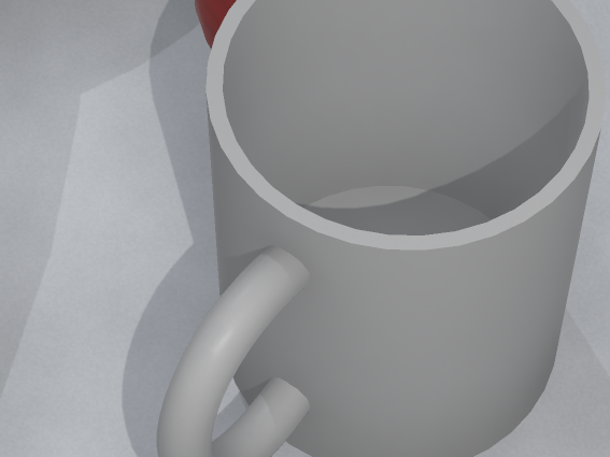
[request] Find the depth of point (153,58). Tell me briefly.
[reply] That's 50.5 cm.
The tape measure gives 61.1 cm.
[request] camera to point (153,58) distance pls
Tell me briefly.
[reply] No need to estimate: it's 61.1 cm.
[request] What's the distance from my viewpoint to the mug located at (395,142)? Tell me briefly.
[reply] The camera is 56.5 cm from the mug located at (395,142).
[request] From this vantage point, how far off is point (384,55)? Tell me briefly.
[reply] The camera is 53.4 cm from point (384,55).
